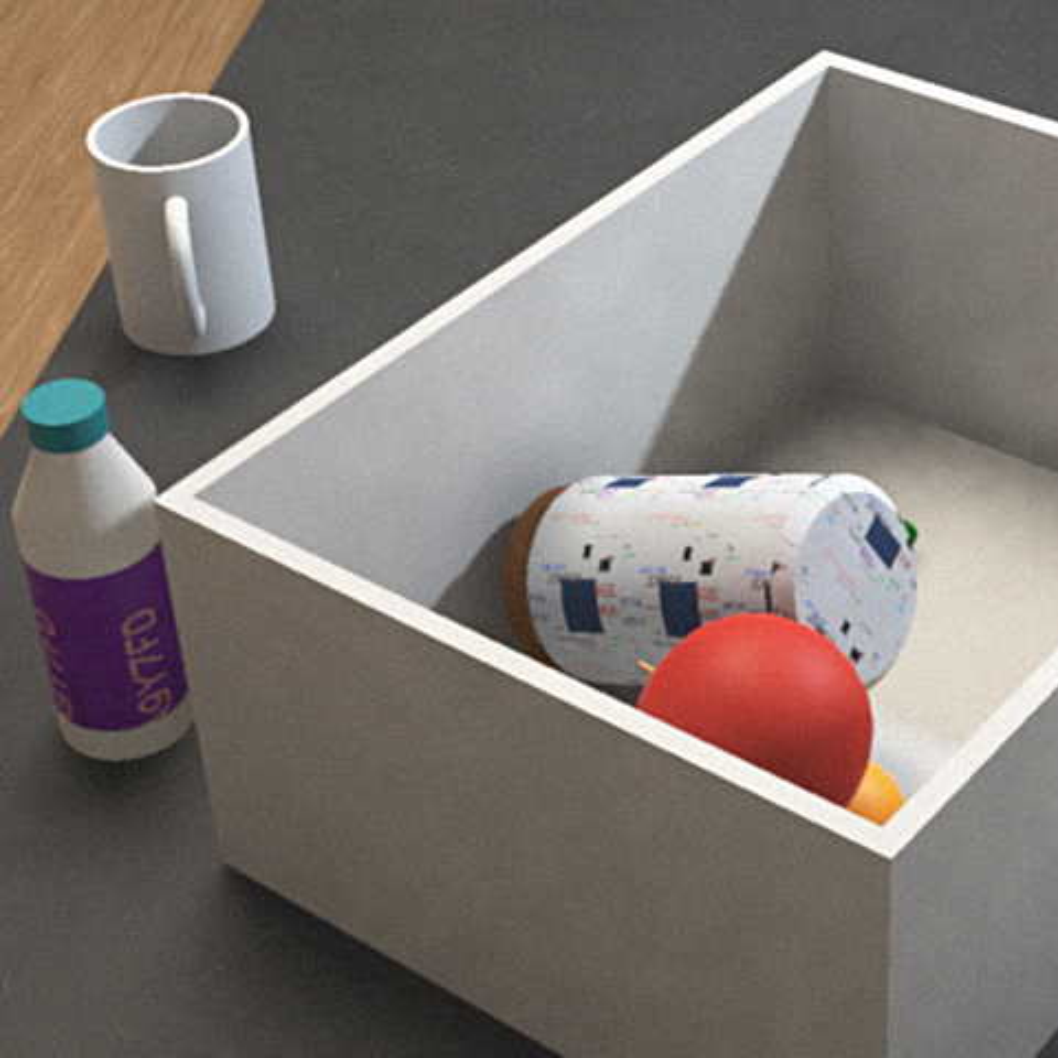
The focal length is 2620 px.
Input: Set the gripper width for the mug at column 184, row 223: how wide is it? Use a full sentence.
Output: The mug at column 184, row 223 has a width of 73 millimeters.
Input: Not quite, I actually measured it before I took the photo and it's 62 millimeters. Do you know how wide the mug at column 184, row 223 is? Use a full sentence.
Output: The width across the mug at column 184, row 223 works out to 62 millimeters.
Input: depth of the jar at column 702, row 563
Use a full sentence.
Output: The distance from the camera to the jar at column 702, row 563 is 818 millimeters.
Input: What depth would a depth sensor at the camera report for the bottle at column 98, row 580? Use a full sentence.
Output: The camera depth at the bottle at column 98, row 580 is 841 millimeters.
